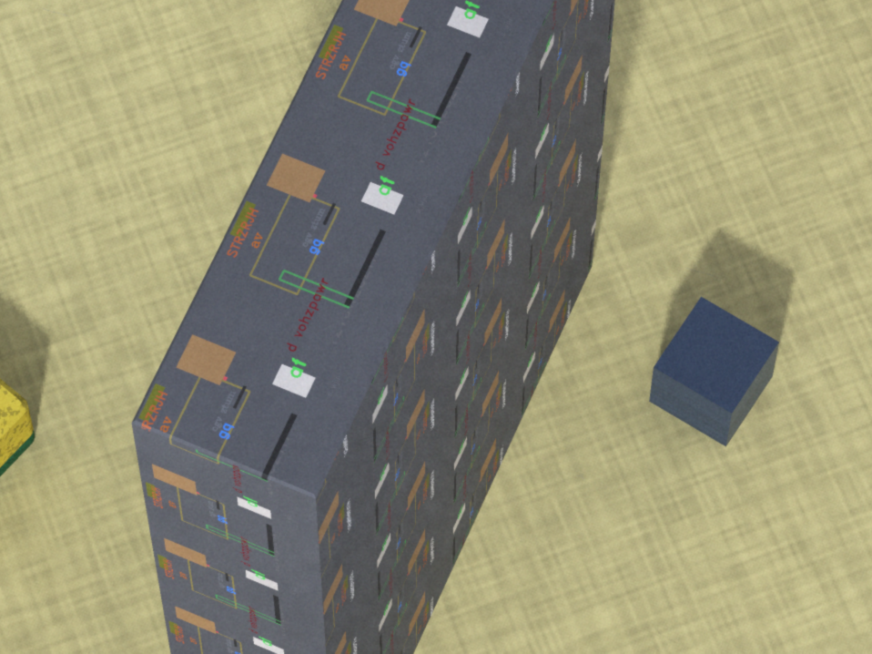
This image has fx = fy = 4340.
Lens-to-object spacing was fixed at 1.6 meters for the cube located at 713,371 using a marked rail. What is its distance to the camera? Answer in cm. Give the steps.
Distance from the camera ≈ 160.0 cm (as stated)
Answer: 160.0 cm
